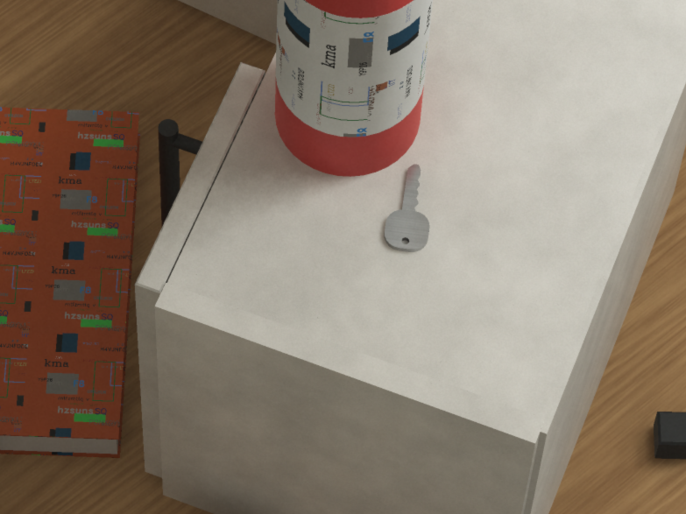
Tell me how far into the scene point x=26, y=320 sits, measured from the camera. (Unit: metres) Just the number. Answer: 1.8
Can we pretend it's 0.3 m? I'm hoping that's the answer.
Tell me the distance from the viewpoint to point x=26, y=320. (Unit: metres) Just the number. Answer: 1.8
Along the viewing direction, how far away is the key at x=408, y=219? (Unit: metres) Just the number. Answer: 1.6
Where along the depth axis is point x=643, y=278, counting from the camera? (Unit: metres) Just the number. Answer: 1.9
